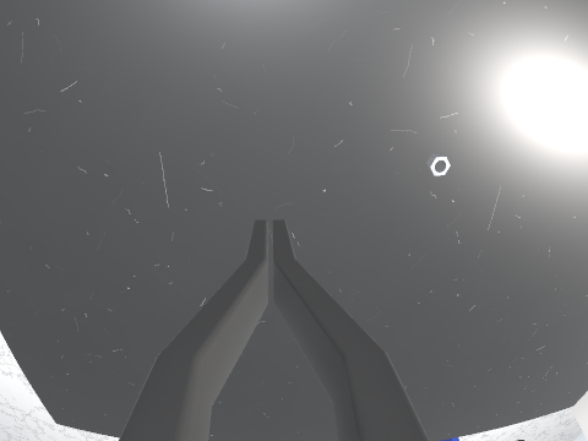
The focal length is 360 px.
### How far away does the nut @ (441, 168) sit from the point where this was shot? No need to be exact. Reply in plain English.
The depth is 9 in.

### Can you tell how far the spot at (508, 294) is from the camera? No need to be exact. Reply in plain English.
It's roughly 12 in from the lens.

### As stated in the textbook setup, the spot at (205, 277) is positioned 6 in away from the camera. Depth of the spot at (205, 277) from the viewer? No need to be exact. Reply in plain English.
6 in.

